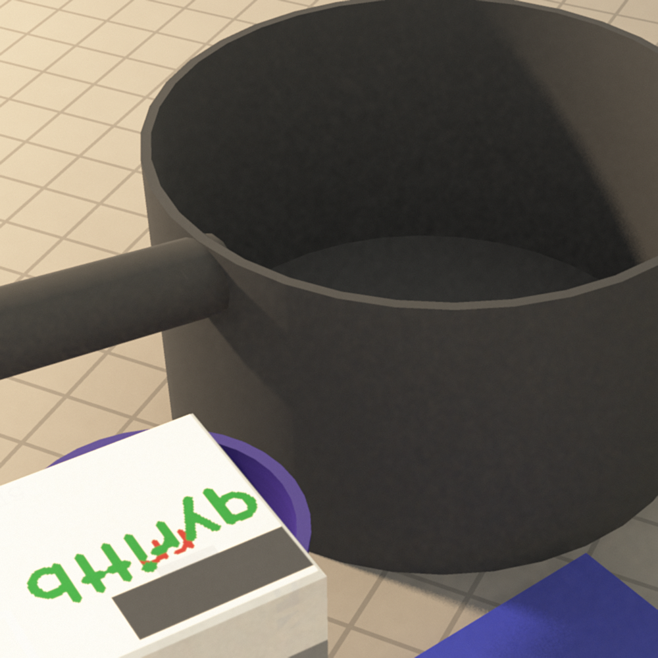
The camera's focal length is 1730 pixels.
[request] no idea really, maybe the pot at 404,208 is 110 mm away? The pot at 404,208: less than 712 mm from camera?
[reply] yep
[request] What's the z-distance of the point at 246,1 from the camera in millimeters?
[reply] It's about 763 mm away.
